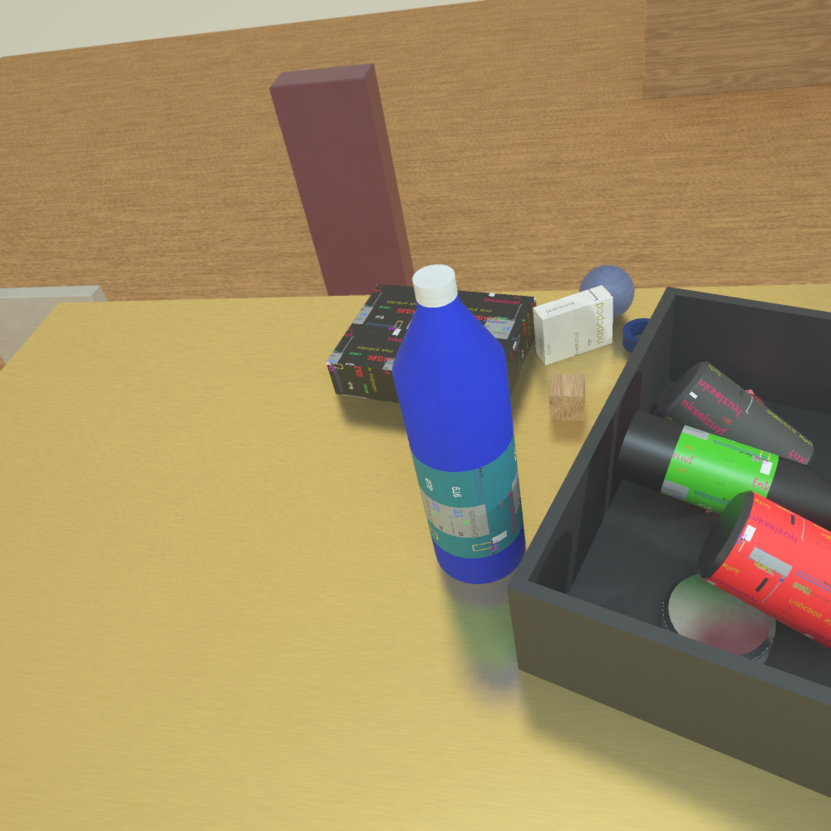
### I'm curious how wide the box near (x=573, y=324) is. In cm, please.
9.3 cm.

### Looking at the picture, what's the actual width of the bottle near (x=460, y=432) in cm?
8.5 cm.

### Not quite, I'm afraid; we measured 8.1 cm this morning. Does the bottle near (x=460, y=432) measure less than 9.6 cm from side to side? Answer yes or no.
Yes.

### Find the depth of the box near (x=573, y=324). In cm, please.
87.1 cm.

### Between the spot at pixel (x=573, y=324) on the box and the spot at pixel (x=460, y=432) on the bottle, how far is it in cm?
35.2 cm.

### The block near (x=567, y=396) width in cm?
3.6 cm.

